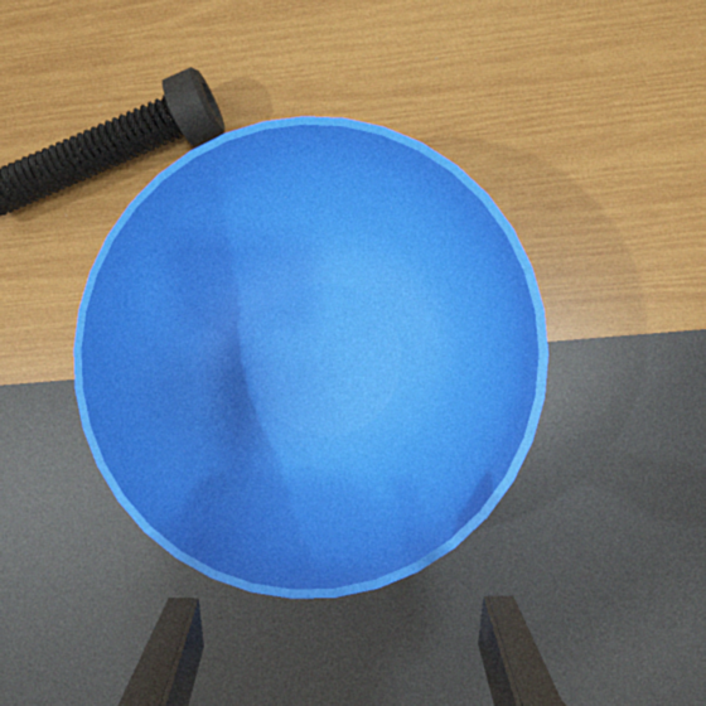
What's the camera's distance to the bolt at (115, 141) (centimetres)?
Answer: about 25.9 centimeters
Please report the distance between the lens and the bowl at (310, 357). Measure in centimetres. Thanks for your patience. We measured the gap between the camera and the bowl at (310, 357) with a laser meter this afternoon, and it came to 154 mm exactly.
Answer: 15.4 centimeters
